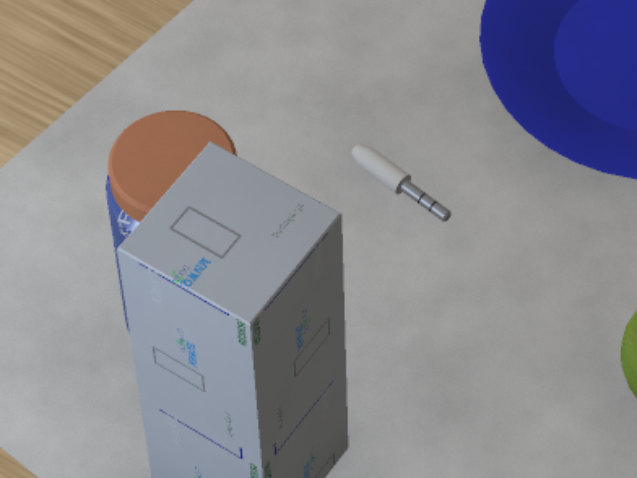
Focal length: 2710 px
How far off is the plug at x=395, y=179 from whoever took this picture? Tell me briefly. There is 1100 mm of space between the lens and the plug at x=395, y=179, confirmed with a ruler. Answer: The depth is 1100 mm.
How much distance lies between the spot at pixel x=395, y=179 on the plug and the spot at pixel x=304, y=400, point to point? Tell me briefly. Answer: Straight line: 159 mm.
